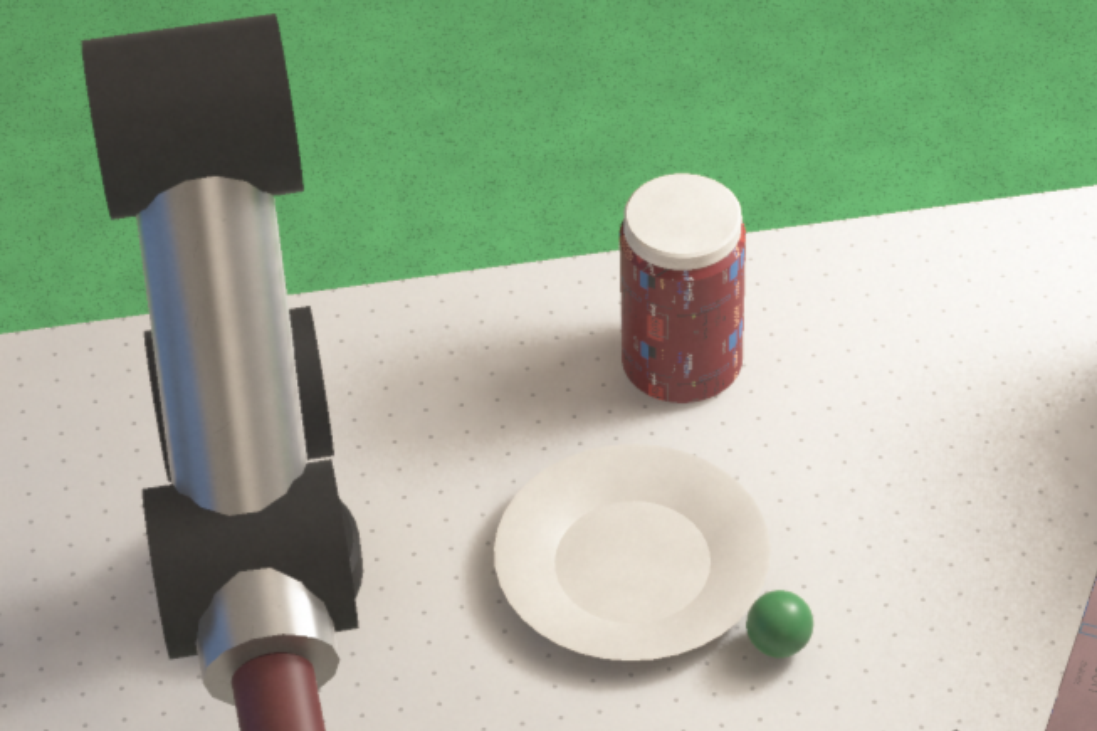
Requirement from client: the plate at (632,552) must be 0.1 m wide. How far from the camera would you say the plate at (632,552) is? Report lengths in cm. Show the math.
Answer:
True span ~ 17.8 cm
Edges: (494, 552), (770, 552)
Span in pixels = 770 - 494 = 276 px
Focal length ~ 3110 px
Depth = focal length * true span / span in pixels = 3110 * 17.8 / 276 = 200.6 cm
